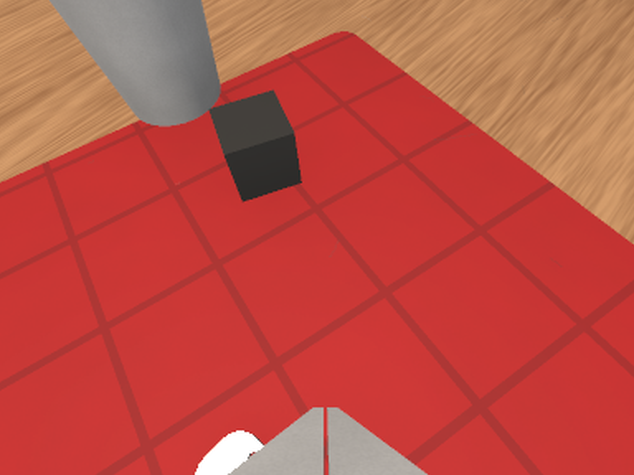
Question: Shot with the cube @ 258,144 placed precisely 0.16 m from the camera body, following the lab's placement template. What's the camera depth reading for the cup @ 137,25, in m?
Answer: about 0.17 m

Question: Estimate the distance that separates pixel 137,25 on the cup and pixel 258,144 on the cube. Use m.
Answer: about 0.08 m

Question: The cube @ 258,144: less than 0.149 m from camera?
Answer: nope

